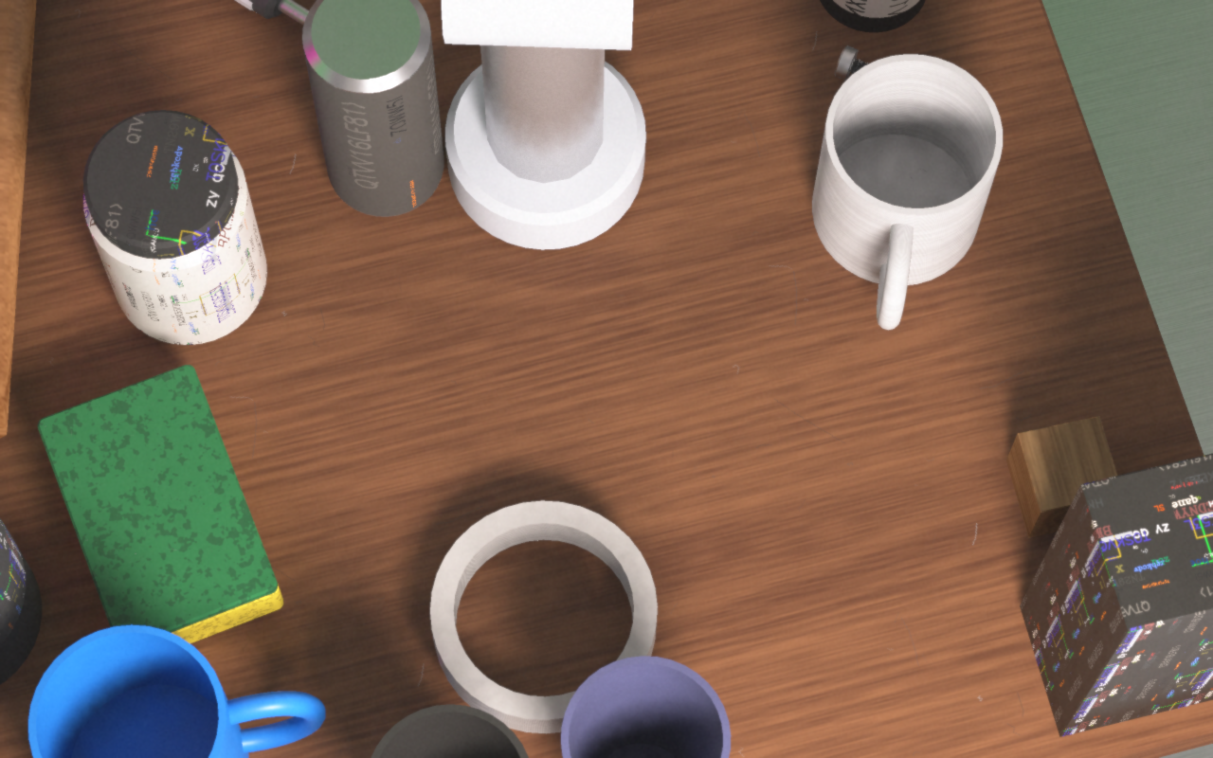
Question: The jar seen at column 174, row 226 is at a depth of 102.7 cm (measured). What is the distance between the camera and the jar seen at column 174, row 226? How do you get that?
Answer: Depth = 102.7 cm, as given
Answer: 102.7 cm
